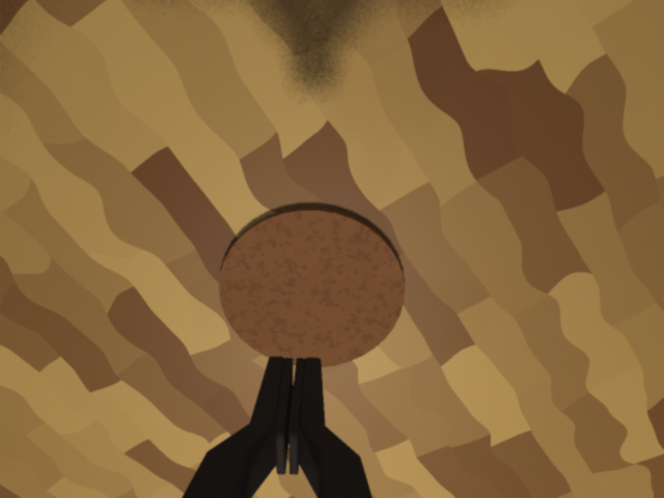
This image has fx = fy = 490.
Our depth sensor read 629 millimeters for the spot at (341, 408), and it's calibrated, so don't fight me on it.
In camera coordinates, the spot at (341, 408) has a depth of 629 millimeters.
